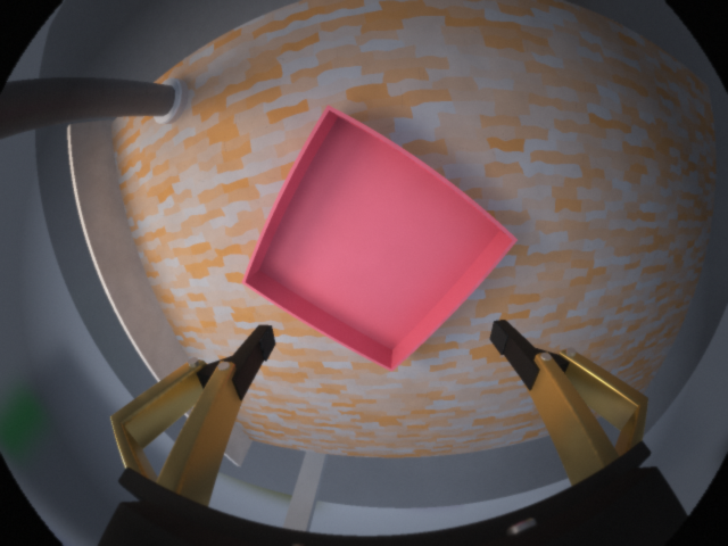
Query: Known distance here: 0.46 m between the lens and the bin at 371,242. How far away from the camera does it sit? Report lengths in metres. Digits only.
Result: 0.46
